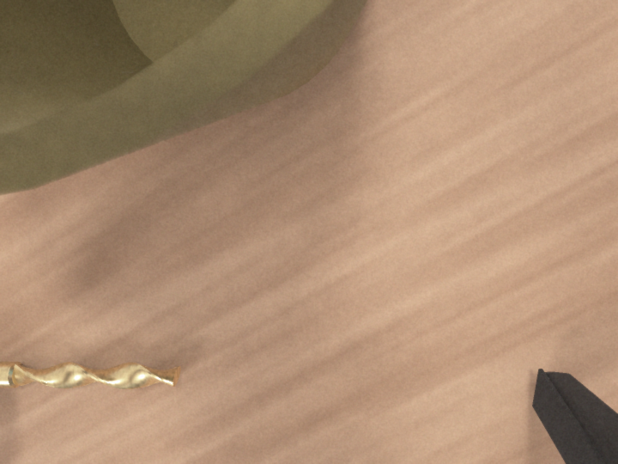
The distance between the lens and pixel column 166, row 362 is 115mm.
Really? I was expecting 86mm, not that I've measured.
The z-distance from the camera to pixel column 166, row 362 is 115mm.
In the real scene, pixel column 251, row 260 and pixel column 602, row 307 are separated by 67mm, point to point.
